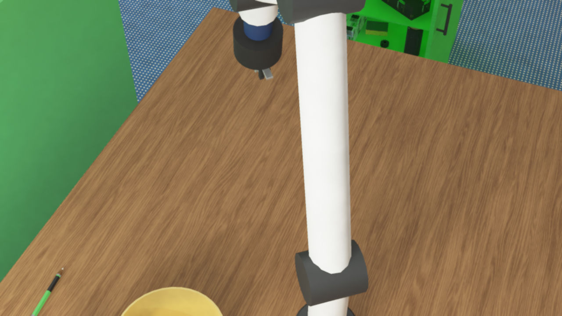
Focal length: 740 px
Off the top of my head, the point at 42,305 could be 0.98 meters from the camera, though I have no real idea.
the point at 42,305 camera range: 1.26 meters
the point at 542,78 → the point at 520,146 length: 1.39 meters
